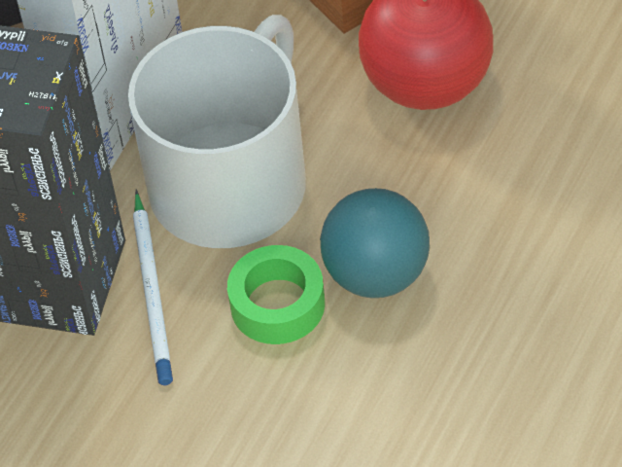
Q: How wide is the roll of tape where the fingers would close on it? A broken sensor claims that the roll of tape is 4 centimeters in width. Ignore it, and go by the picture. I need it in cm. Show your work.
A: Depth ~ 105.5 cm
Endpoints: (228, 294), (324, 294)
Span in pixels = 324 - 228 = 96 px
Focal length ~ 2050 px
Physical span = depth * span in pixels / focal length = 105.5 * 96 / 2050 = 4.9 cm
